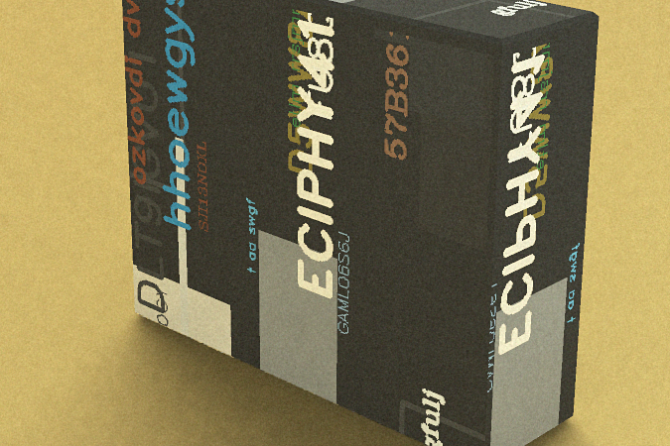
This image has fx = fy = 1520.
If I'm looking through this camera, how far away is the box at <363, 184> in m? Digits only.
0.26

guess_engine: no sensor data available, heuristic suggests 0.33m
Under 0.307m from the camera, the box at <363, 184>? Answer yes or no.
yes

